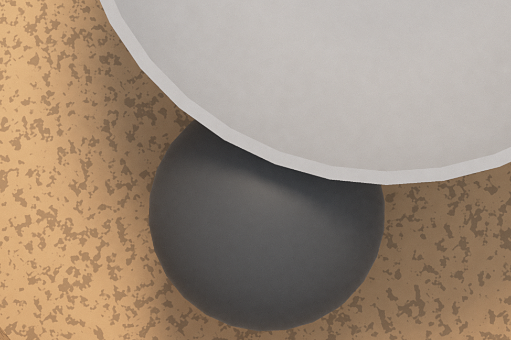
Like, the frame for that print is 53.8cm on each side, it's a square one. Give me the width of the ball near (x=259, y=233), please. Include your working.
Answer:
Distance ≈ 41.1 cm
Edges: (149, 200), (365, 276)
Apparent size = √((365 - 149)² + (276 - 200)²) = 229 px
Focal length ≈ 1740 px
Actual size = distance · apparent size / focal length = 41.1 · 229 / 1740 = 5.4 cm
